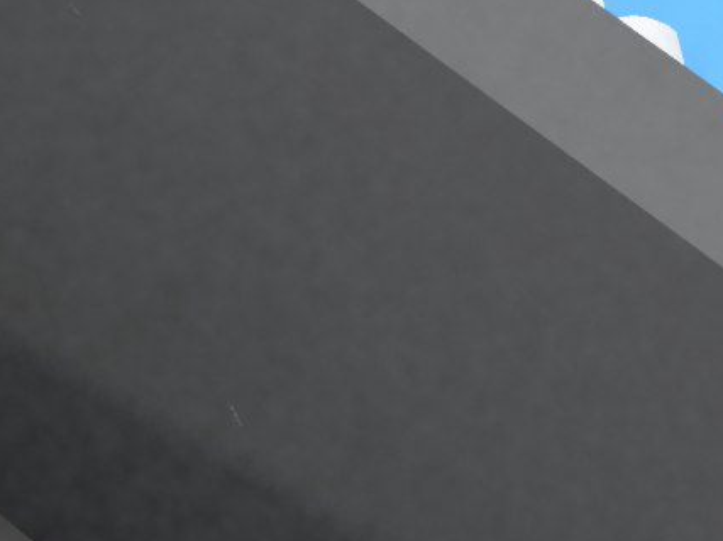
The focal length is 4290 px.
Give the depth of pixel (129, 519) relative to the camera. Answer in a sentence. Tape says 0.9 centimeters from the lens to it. 0.9 centimeters can't be right. It looks like about 52.3 centimeters.
